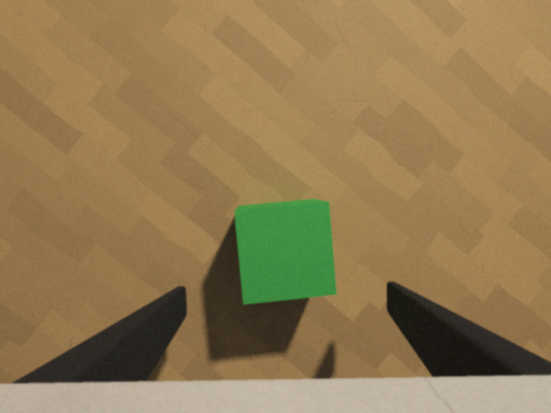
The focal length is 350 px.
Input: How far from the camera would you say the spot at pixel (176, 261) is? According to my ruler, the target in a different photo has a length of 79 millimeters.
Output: Approx. 179 millimeters.
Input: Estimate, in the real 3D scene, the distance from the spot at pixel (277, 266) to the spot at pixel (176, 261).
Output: Approx. 63 millimeters.
